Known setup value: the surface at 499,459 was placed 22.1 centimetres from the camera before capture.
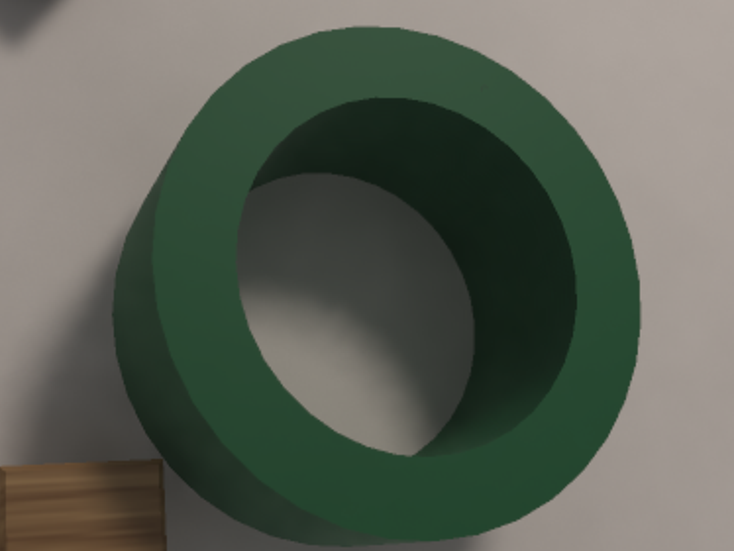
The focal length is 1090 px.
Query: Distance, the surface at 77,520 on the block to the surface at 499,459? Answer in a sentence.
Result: The distance from the surface at 77,520 on the block to the surface at 499,459 is 8.4 centimetres.
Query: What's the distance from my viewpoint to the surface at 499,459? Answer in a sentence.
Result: The camera is separated from the surface at 499,459 by 22.1 centimetres.
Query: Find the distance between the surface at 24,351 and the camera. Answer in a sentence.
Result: The camera sees the surface at 24,351 at a depth of 23.8 centimetres.
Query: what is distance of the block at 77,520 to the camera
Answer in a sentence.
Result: In camera coordinates, the block at 77,520 has a depth of 21 centimetres.
